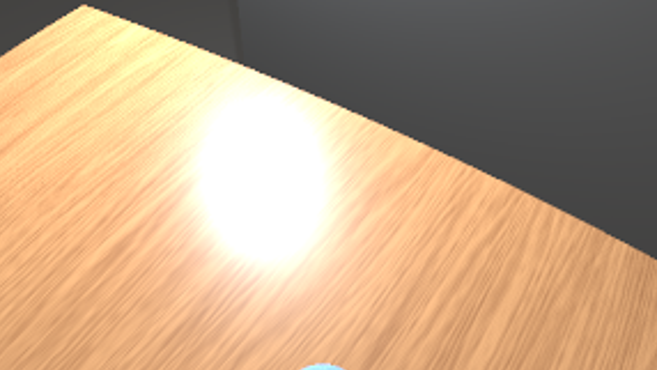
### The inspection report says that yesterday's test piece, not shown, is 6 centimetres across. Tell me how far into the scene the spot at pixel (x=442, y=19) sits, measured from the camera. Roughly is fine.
About 65 centimetres.

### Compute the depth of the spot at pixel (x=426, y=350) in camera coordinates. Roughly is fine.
30 centimetres.

